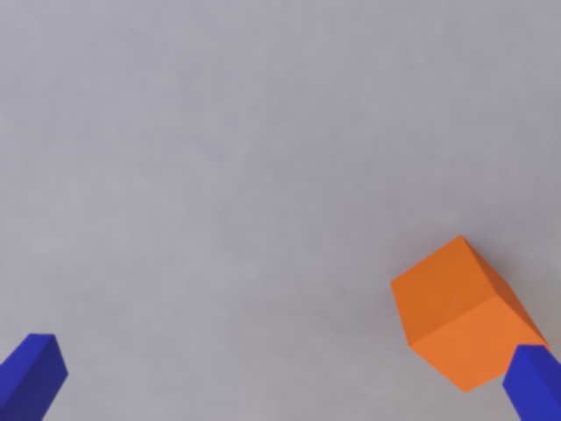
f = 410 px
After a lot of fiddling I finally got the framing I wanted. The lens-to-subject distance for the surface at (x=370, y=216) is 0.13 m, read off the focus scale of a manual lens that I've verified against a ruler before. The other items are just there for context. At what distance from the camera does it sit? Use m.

0.13

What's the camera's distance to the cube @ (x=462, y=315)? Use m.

0.112

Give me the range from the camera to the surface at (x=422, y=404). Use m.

0.176

